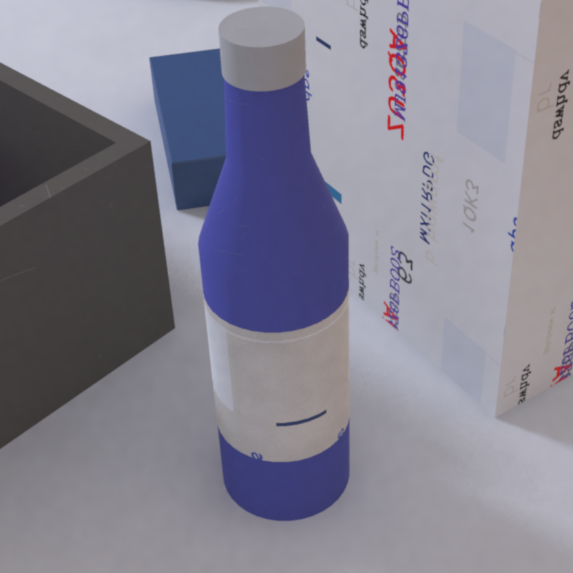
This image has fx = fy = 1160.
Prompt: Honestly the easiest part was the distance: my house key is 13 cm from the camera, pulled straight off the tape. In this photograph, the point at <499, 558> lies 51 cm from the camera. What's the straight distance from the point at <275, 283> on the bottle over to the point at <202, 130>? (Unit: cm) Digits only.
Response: 30

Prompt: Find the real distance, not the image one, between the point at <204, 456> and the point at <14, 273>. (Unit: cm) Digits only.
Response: 12.6

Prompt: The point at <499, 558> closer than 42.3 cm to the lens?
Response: no

